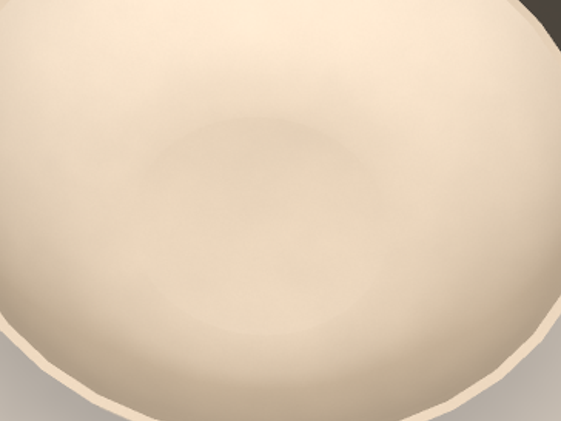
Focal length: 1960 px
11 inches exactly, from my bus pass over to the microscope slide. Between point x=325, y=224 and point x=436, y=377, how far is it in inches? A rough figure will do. 3
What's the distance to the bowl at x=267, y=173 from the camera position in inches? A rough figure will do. 24
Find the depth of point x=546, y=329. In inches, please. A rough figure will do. 22
